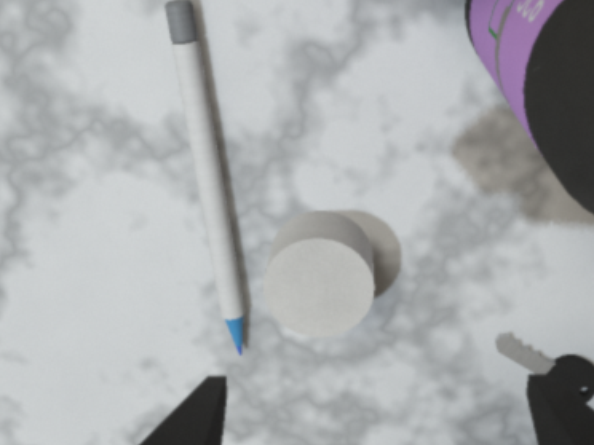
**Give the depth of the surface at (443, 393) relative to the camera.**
Approximately 0.33 meters.

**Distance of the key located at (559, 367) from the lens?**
Approximately 0.31 meters.

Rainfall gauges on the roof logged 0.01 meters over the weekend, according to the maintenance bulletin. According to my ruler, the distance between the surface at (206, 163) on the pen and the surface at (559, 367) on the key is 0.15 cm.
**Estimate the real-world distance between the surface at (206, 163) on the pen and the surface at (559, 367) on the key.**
Roughly 0.15 meters. The 0.15 cm figure must have the wrong number or unit.

